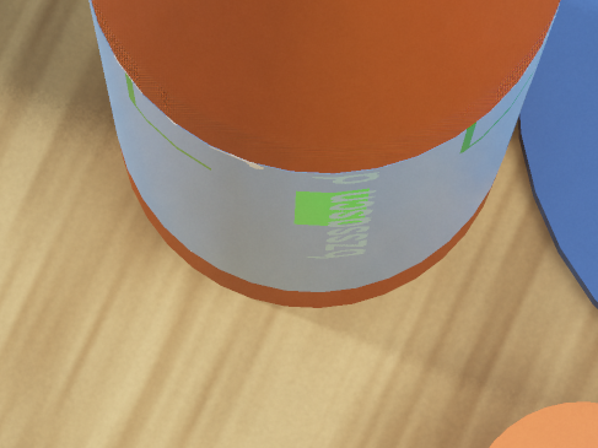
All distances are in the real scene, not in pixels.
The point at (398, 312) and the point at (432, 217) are 5 cm apart.
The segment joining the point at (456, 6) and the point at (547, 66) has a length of 13.2 cm.
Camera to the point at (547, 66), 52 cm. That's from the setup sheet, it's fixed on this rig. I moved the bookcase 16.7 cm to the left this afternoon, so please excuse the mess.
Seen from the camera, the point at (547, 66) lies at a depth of 52 cm.
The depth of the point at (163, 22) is 38.5 cm.
